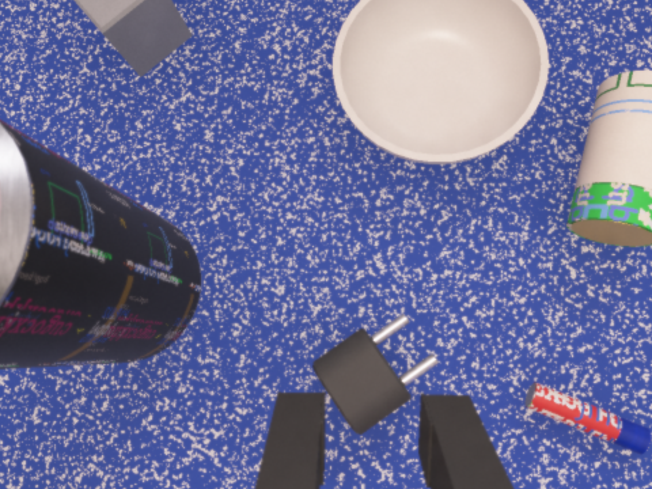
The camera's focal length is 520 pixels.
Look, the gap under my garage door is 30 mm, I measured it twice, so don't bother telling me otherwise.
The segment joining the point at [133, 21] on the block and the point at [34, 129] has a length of 78 mm.
